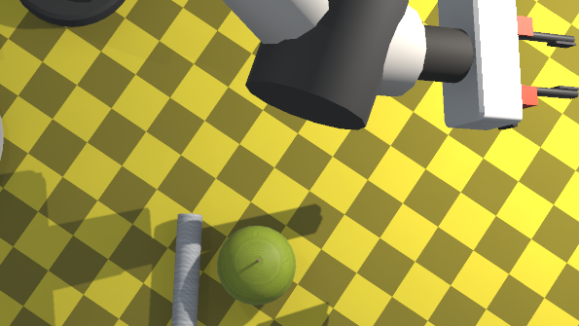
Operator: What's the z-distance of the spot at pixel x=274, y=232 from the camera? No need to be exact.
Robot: The camera is 5 feet from the spot at pixel x=274, y=232.
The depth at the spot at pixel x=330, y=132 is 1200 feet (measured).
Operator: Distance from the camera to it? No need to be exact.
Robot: 1200 feet can't be right. It looks like about 6 feet.
